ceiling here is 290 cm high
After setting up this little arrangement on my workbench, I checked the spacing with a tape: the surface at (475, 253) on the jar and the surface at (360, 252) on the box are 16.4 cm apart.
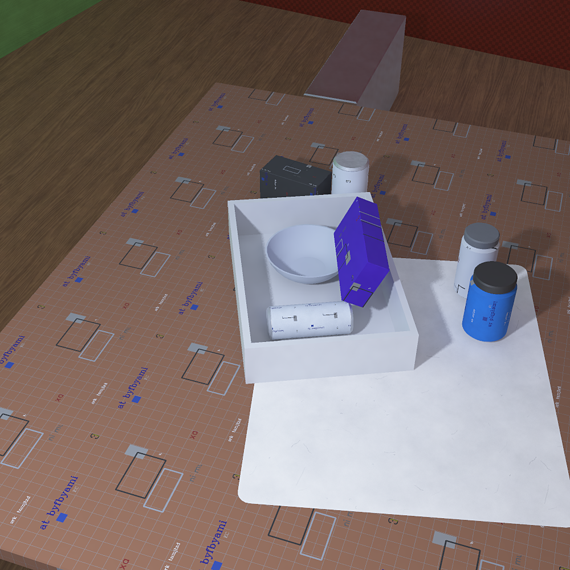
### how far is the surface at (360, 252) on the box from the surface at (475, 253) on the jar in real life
16.4 cm.

